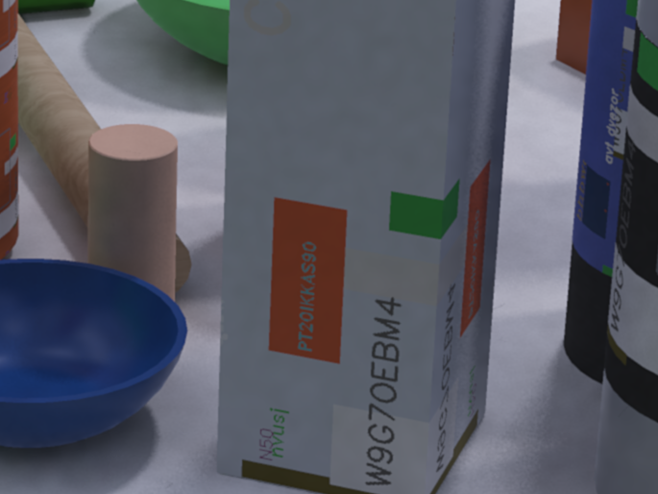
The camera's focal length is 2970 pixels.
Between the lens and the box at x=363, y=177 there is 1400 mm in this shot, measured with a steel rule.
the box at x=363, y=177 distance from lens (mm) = 1400
